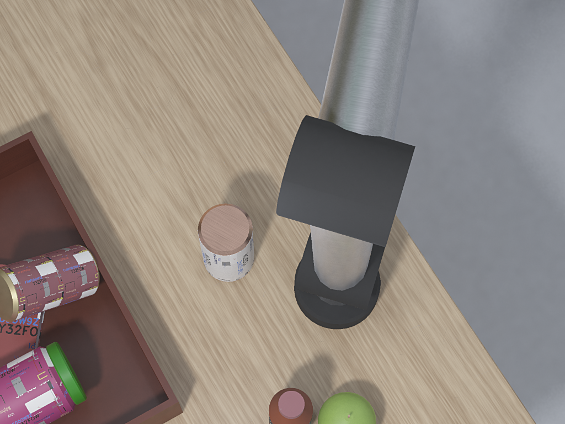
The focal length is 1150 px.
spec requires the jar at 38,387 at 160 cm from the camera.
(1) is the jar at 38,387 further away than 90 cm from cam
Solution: yes
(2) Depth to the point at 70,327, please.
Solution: The depth of the point at 70,327 is 146.6 cm.
